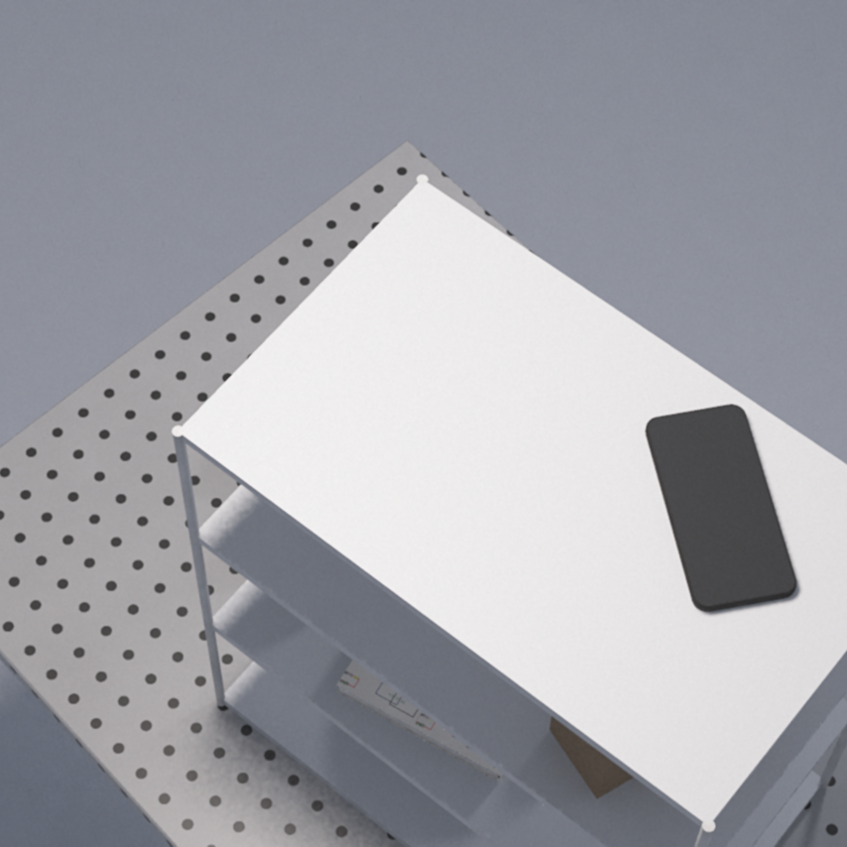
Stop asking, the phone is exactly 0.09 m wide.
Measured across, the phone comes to 0.09 m.
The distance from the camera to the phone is 2.03 m.
